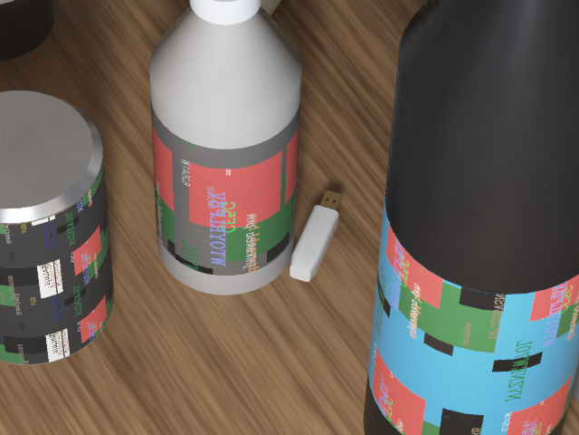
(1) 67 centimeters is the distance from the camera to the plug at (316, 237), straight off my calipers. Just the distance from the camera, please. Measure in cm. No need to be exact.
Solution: 67 centimeters
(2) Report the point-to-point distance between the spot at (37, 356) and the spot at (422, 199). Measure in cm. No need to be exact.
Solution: 18 centimeters
